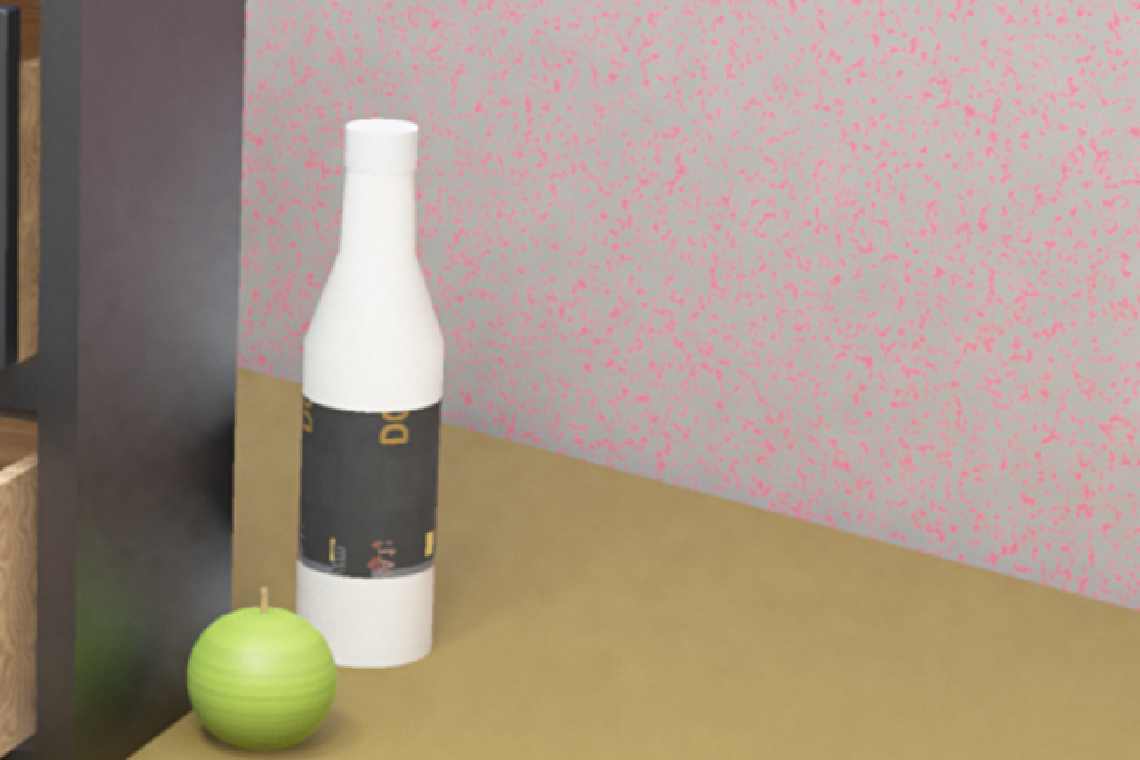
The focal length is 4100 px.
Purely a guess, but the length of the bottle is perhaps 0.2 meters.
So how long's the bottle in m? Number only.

0.24

